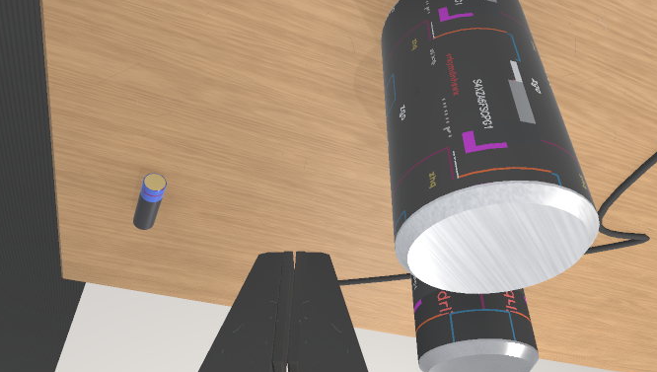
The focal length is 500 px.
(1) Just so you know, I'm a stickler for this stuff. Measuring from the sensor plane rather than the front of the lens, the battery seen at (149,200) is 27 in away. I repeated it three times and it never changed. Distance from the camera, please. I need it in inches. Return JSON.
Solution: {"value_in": 27}
